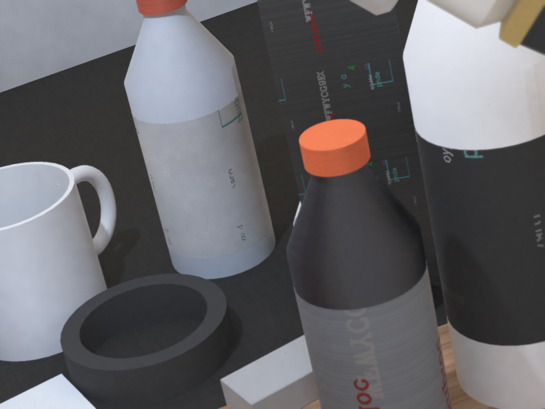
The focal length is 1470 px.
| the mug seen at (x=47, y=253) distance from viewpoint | 34 inches |
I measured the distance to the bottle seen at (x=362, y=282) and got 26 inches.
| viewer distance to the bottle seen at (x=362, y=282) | 26 inches |
